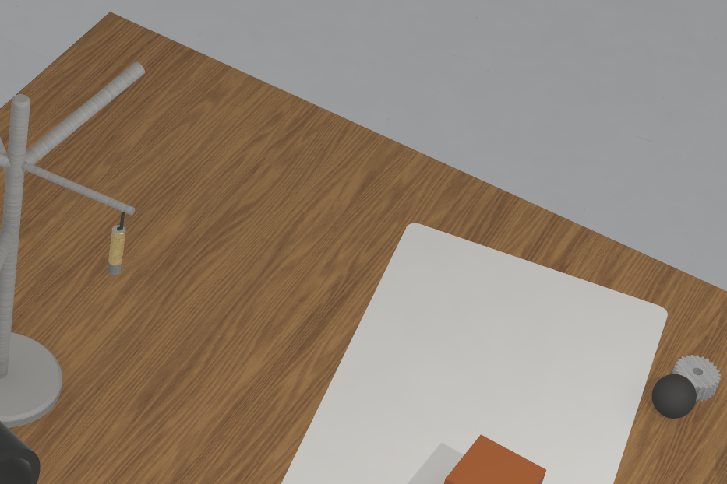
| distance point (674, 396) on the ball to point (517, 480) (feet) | 0.7 |
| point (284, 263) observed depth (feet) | 6.7 |
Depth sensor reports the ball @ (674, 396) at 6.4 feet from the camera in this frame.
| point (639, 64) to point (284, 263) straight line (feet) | 5.9 |
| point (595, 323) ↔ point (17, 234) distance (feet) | 1.9 |
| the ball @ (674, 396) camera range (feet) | 6.4 |
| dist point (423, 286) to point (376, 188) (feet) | 0.5 |
